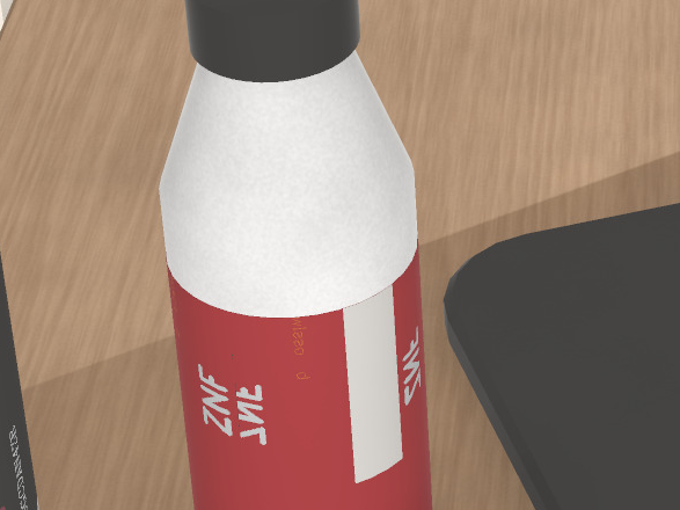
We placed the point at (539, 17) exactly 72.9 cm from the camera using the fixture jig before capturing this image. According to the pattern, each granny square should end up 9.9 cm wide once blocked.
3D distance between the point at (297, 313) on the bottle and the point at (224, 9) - 5.6 cm.
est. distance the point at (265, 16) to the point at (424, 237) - 19.2 cm.
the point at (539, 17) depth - 72.9 cm.
